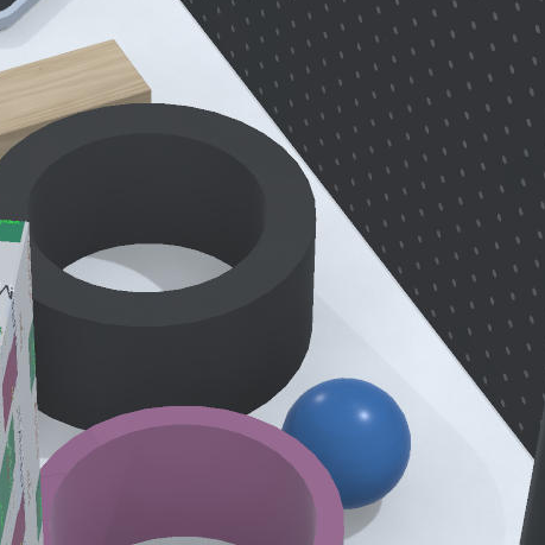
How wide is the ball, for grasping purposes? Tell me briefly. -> It measures about 38 mm.
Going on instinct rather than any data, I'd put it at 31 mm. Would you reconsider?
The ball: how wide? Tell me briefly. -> The ball: about 38 mm.
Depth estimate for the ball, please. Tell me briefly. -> Estimated at 946 mm.
